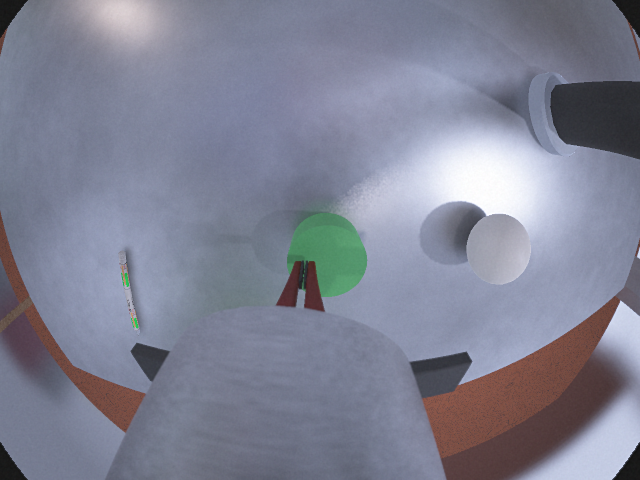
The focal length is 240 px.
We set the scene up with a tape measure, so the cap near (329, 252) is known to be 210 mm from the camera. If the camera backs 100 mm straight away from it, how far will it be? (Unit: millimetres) 310
